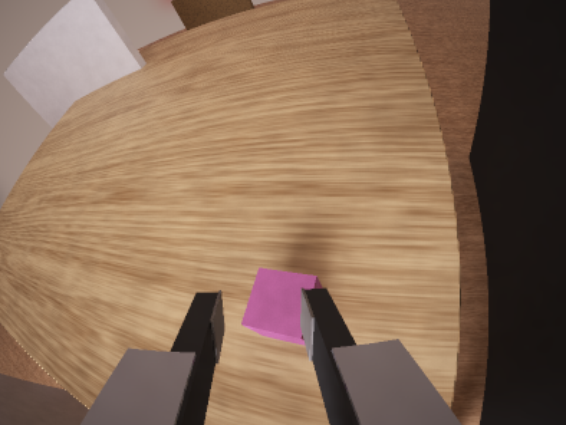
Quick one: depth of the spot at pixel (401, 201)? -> ~298 mm.
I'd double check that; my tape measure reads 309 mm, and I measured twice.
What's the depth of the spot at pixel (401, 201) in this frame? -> 309 mm.
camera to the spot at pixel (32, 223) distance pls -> ~576 mm.
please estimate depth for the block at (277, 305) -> ~231 mm.
